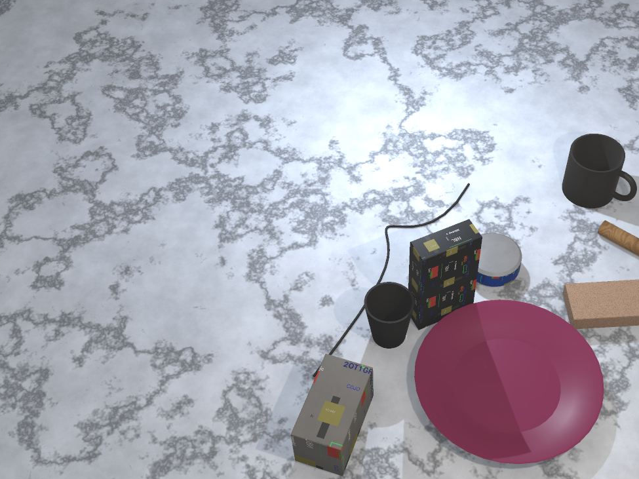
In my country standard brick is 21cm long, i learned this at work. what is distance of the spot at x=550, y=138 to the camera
157.4cm
